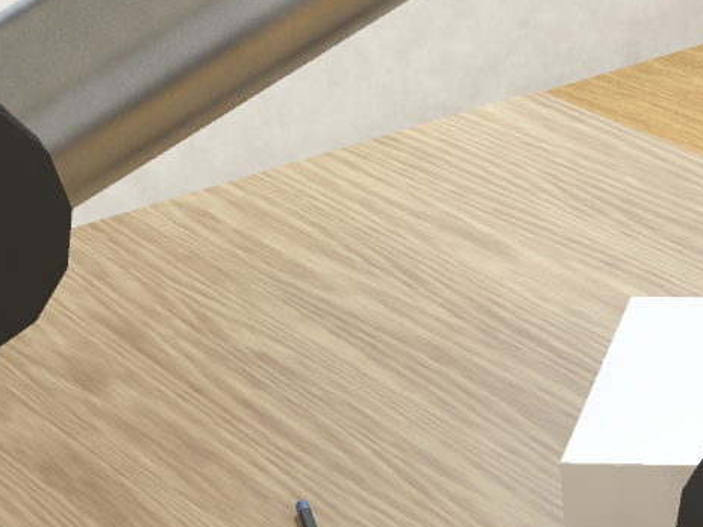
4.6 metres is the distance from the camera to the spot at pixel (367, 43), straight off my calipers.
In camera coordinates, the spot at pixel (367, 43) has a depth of 4.6 metres.
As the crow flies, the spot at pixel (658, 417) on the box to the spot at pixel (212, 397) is 0.3 metres.
